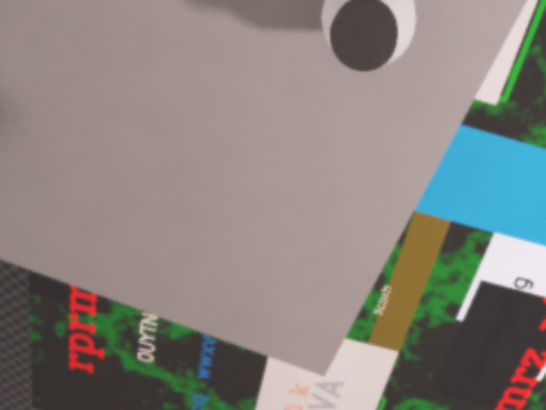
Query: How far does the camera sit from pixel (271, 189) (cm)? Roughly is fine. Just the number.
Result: 46
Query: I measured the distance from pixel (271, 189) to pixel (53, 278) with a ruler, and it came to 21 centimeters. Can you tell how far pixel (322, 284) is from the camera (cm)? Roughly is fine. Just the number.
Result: 48
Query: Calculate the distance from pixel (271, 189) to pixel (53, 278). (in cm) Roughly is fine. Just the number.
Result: 21
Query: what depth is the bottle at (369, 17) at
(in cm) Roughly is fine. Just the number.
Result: 26
